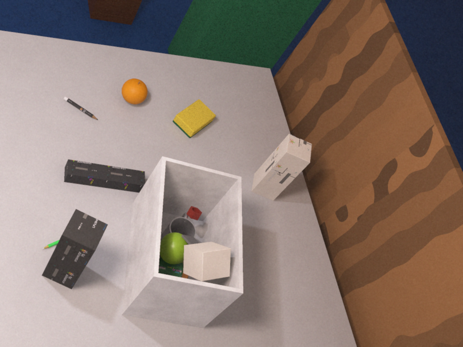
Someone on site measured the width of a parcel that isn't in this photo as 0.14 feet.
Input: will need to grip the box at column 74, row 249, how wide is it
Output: Around 0.2 feet, I'd say.
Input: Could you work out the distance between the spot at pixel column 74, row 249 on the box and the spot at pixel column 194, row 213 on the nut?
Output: Roughly 1.2 feet.
